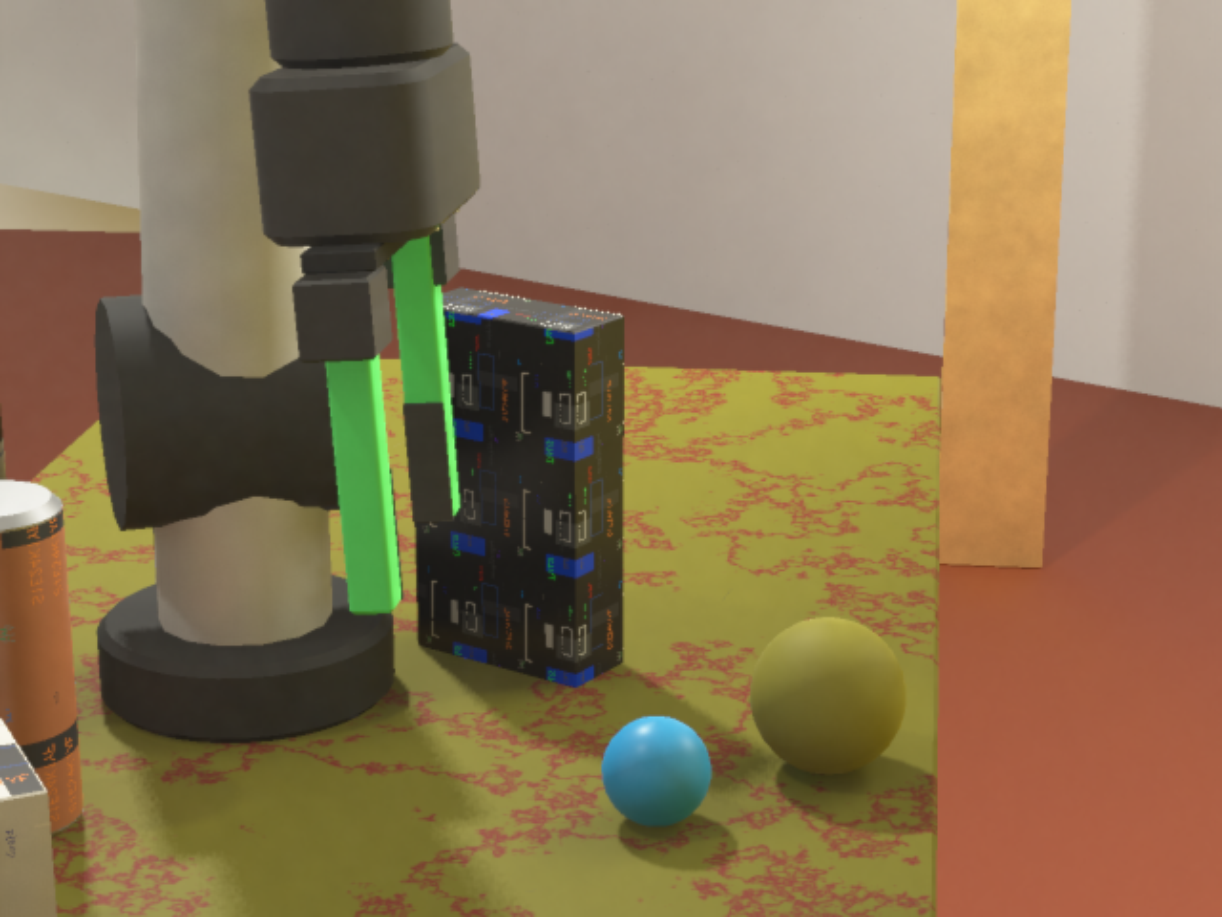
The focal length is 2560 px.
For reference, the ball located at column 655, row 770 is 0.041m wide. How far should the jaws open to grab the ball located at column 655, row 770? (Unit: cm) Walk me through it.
Physical size = 4.1 cm (as stated)
Answer: 4.1 cm
